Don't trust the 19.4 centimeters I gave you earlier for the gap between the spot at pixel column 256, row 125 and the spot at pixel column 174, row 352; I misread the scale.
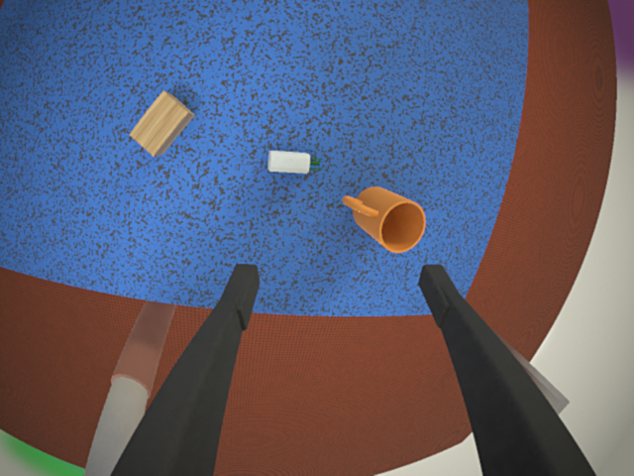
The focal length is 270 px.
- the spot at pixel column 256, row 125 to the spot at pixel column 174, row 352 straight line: 158.3 centimeters.
